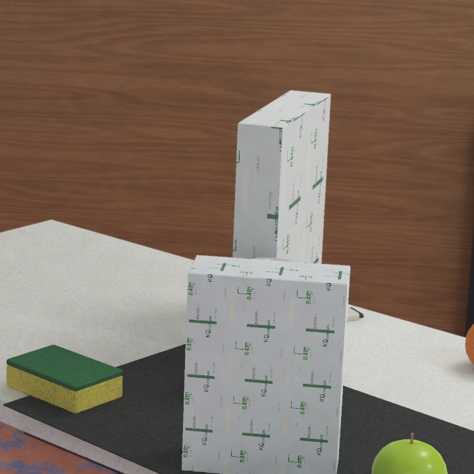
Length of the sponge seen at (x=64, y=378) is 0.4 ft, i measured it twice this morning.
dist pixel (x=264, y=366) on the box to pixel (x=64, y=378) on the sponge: 0.8 ft
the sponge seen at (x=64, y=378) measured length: 0.4 ft
